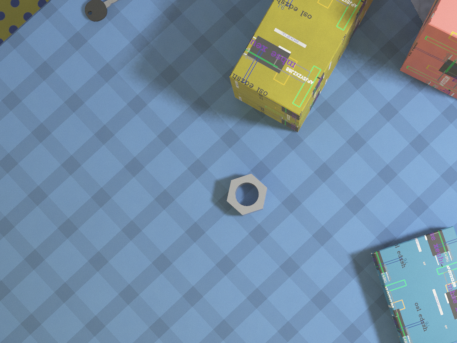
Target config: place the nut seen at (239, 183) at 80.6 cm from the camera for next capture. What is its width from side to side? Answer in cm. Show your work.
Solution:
Distance ≈ 84.2 cm
Opposite edges: (229, 191), (264, 198)
Span in the image = √((264 − 229)² + (198 − 191)²) = 36 px
Focal length ≈ 960 px
True span = distance × span in the image / focal length = 84.2 × 36 / 960 = 3.2 cm
